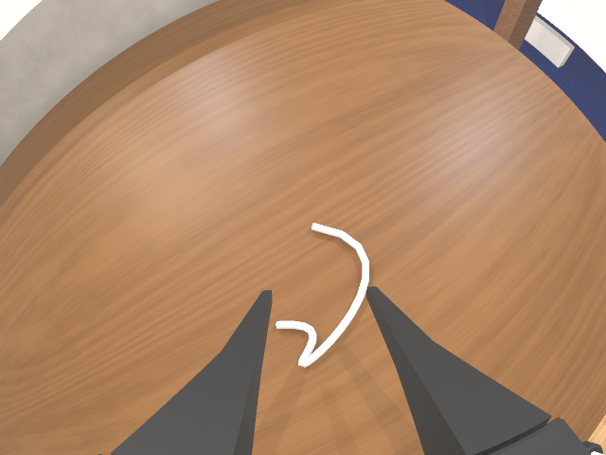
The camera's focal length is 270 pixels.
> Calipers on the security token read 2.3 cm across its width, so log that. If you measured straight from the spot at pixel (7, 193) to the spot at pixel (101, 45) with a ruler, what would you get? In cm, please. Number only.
33.9
